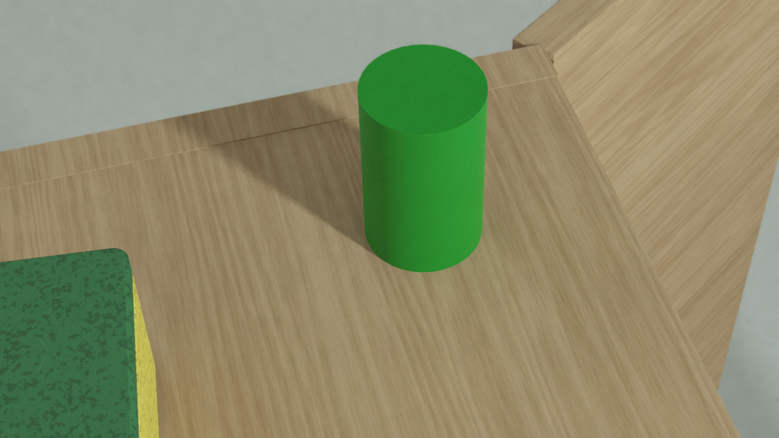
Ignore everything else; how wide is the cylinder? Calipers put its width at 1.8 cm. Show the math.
True span = 1.8 cm (from the question)
There's nothing to calculate: the width is 1.8 cm.
